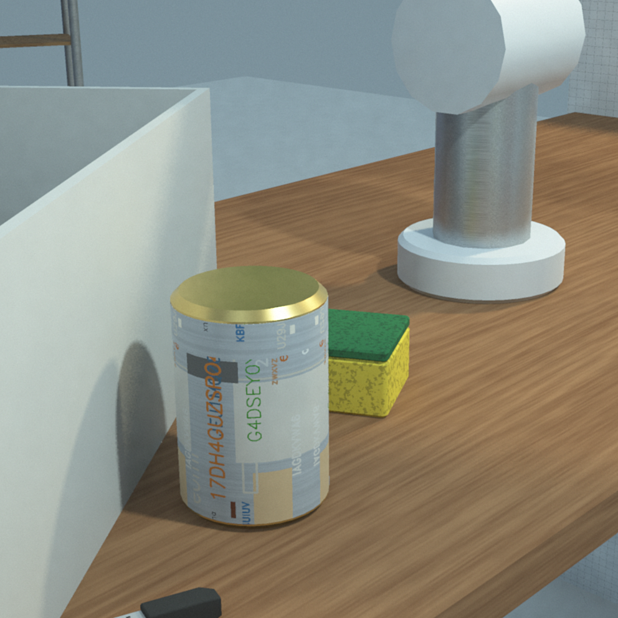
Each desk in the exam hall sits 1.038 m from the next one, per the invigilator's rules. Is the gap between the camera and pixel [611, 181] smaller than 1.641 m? yes
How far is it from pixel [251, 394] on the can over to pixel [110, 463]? approximately 0.08 m
